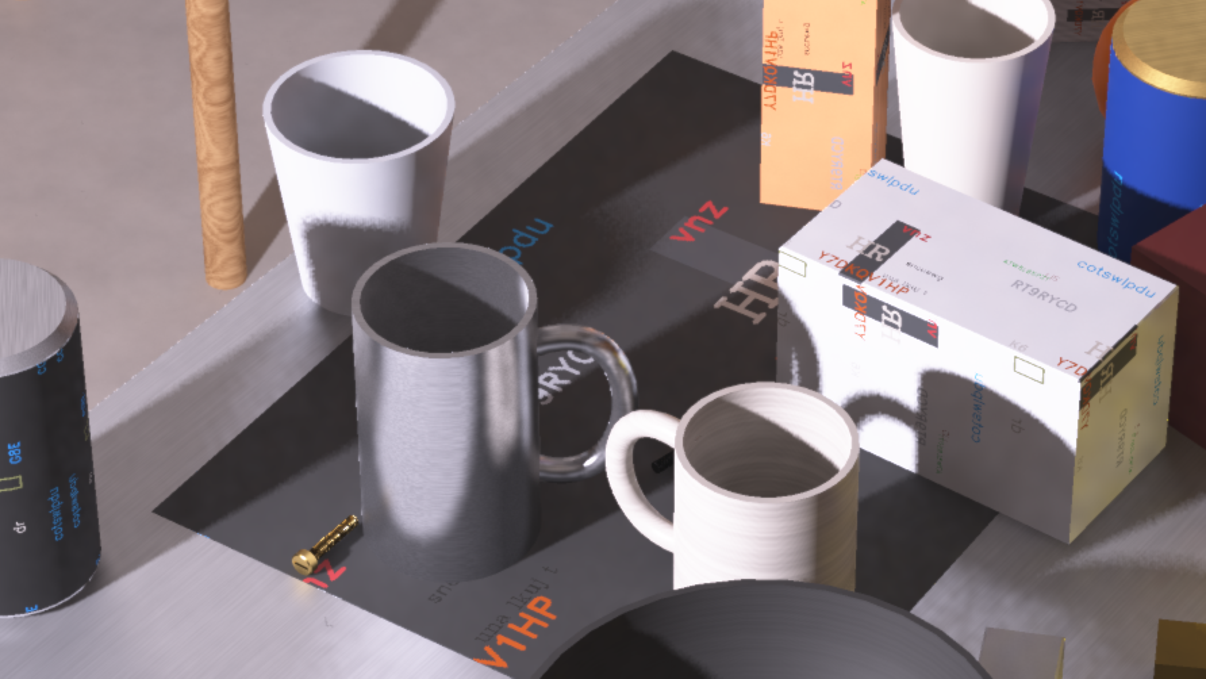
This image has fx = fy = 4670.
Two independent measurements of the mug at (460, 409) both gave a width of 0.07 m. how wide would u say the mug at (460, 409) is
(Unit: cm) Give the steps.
Physical size ~ 7.0 cm (as stated)
No estimate is needed, so the answer is 7.0 cm.
